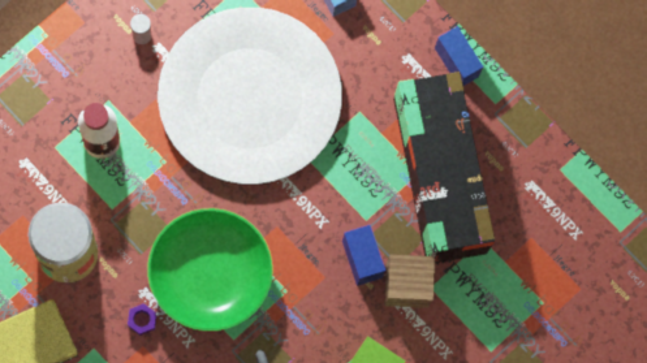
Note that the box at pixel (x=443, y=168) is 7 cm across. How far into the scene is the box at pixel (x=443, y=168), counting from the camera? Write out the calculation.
True size = 7.0 cm (as stated)
Opposite edges: (409, 174), (478, 160)
Size in the image = sqrt((478 - 409)^2 + (174 - 160)^2) = 70 px
Focal length: about 1820 px
Depth = focal length * true size / size in the image = 1820 * 7.0 / 70 = 182.0 cm
